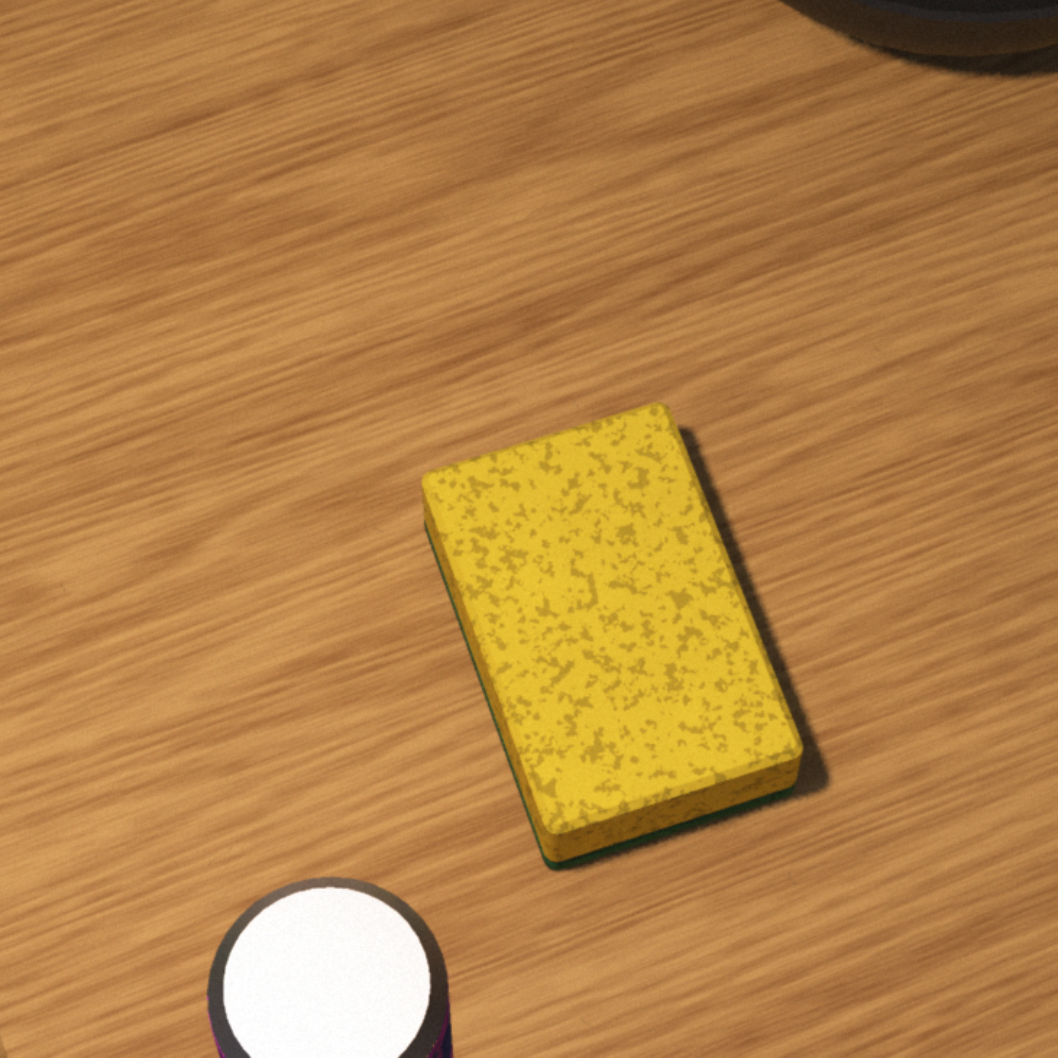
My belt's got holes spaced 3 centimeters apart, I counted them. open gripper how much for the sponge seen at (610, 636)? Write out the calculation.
Distance from the camera ≈ 91.0 cm
Edges: (480, 679), (740, 586)
Size in the image = √((740 − 480)² + (679 − 586)²) = 276 px
Focal length ≈ 3460 px
Actual size = distance from the camera × size in the image ÷ focal length = 91.0 × 276 ÷ 3460 = 7.3 cm
